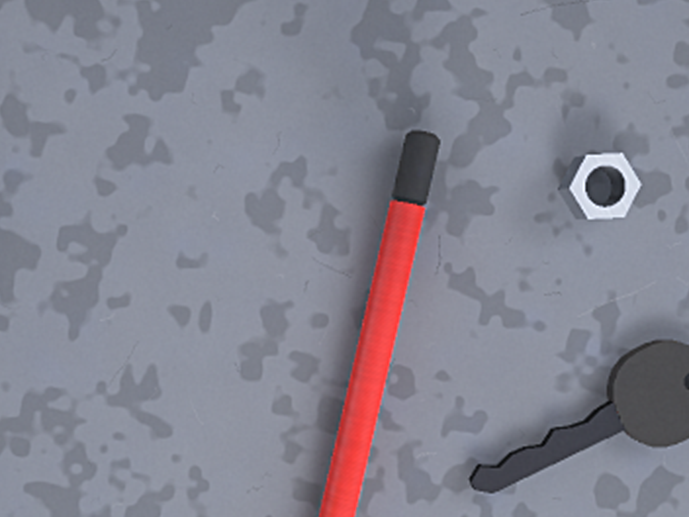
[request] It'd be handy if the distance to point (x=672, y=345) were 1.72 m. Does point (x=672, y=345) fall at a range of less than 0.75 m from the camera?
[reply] Yep
